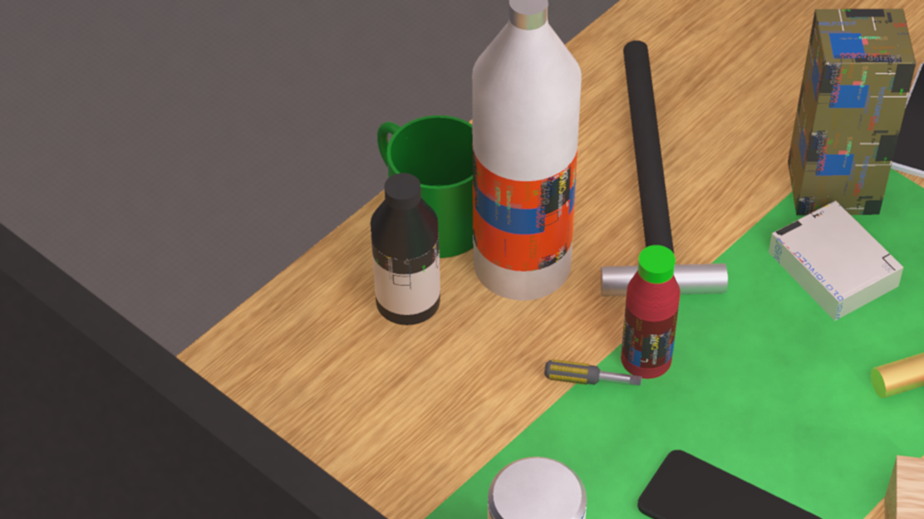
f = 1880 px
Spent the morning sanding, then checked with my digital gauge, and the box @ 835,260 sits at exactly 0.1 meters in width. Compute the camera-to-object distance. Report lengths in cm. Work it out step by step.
Physical span = 10.0 cm, as given
Opposite edges: (796, 221), (874, 299)
Span in pixels = √((874 - 796)² + (299 - 221)²) = 110 px
Distance = focal length × physical span / span in pixels = 1880 × 10.0 / 110 = 170.9 cm
